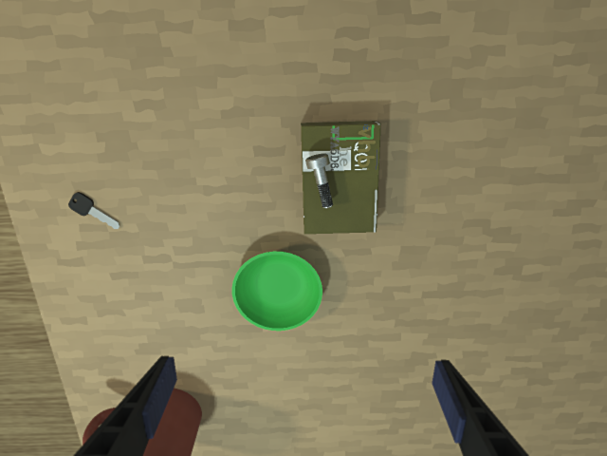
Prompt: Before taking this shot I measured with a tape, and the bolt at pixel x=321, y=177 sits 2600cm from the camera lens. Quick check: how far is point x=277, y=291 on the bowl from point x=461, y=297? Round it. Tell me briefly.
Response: roughly 19cm

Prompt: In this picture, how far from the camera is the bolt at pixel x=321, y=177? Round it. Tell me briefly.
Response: That 2600cm doesn't fit this picture. I'd estimate 33cm.

